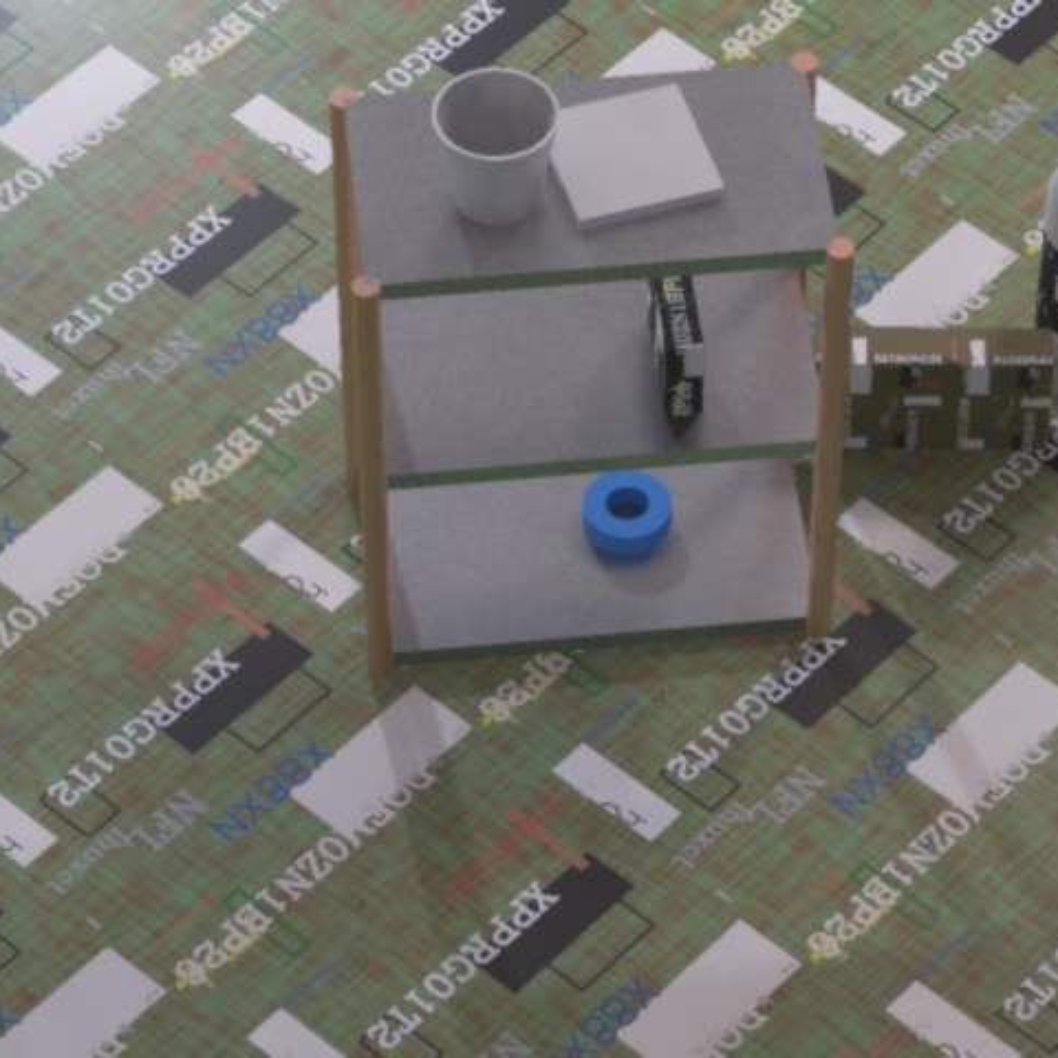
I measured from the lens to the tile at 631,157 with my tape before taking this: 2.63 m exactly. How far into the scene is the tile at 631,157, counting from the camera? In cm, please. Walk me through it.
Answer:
Distance from the camera = 263.0 cm (given)
No estimate is needed, so the answer is 263.0 cm.
